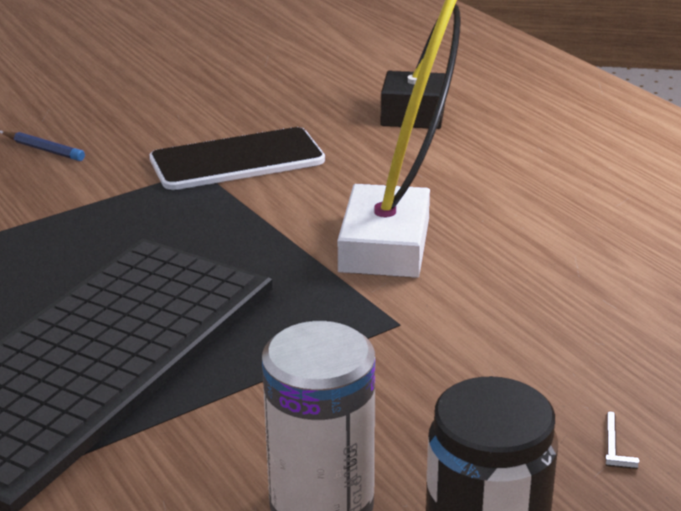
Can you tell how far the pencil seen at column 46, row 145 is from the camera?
Approx. 122.2 cm
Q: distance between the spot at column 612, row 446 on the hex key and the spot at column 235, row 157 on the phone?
Approx. 50.6 cm
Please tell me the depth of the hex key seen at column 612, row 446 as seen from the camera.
Approx. 83.3 cm
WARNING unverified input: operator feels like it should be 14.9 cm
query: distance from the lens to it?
Approx. 83.3 cm
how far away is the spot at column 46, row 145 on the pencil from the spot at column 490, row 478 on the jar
Approx. 68.9 cm
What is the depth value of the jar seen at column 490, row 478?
Approx. 68.6 cm
